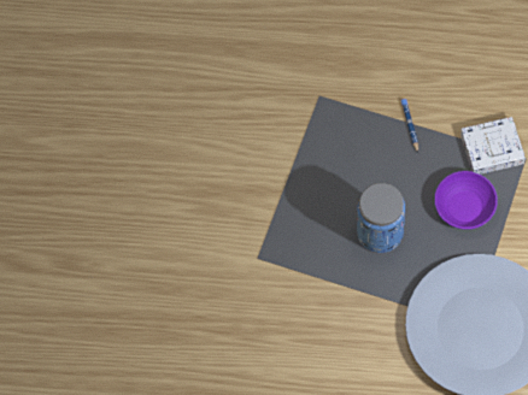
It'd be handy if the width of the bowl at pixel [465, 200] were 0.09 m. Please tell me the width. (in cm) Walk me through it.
Depth ~ 326.8 cm
Edge pixels: (445, 220), (486, 180)
Apparent size = sqrt((486 - 445)**2 + (220 - 180)**2) = 57 px
Focal length ~ 1920 px
Actual size = depth * apparent size / focal length = 326.8 * 57 / 1920 = 9.7 cm
